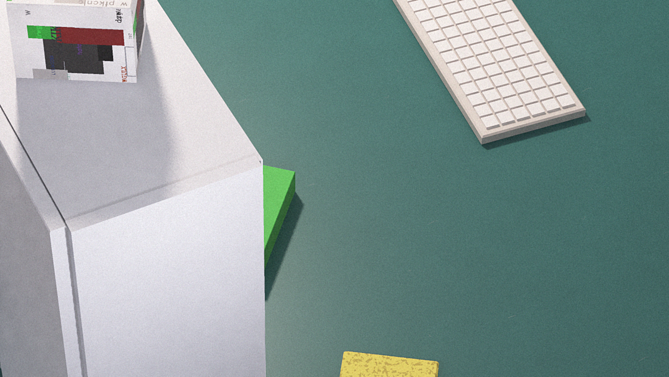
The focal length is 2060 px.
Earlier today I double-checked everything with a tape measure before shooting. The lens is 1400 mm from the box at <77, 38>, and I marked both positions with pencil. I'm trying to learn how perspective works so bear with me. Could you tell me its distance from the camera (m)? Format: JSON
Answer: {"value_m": 1.4}
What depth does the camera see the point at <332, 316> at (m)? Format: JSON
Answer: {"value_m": 1.85}
